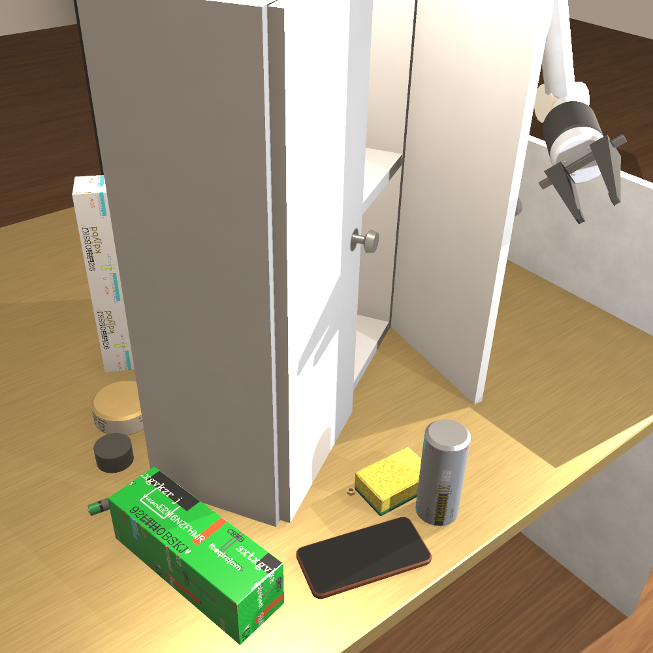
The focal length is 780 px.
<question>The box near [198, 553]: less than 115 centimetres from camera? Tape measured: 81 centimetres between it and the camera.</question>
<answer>yes</answer>
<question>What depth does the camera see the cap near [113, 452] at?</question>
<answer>99 centimetres.</answer>
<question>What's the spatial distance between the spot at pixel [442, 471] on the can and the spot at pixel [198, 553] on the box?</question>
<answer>Straight line: 28 centimetres.</answer>
